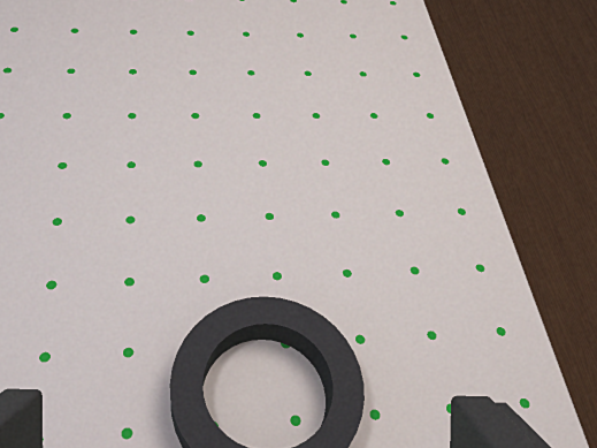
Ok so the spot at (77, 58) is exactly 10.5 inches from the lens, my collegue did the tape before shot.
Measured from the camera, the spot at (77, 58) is 10.5 inches away.
